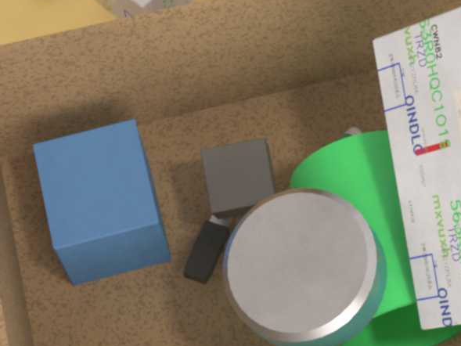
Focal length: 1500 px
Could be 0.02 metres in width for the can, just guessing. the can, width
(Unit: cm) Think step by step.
Depth: about 80.4 cm
Opposite edges: (247, 212), (363, 328)
Size in the image = sqrt((363 - 247)^2 + (328 - 212)^2) = 164 px
True size = depth * size in the image / focal length = 80.4 * 164 / 1500 = 8.8 cm
